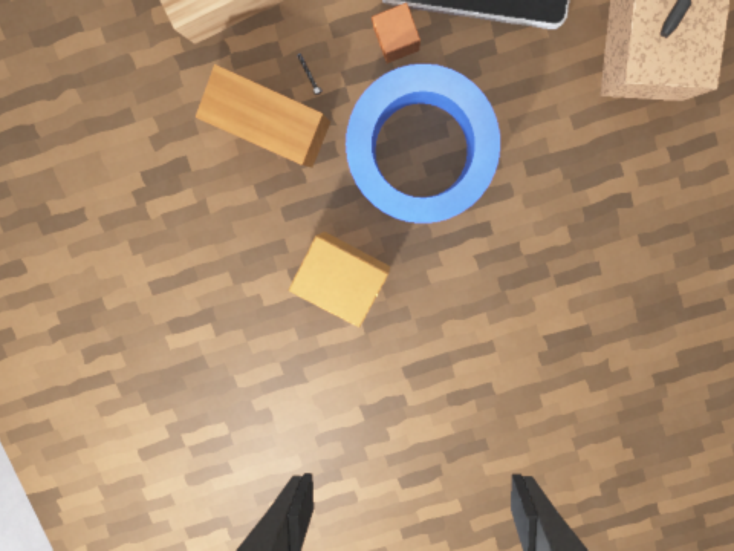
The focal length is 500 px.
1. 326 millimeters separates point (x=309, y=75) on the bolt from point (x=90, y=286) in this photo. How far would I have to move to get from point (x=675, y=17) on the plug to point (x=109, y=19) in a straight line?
535 millimeters.
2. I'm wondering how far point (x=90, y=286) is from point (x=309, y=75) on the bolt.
326 millimeters.
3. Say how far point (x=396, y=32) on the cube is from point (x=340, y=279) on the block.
239 millimeters.
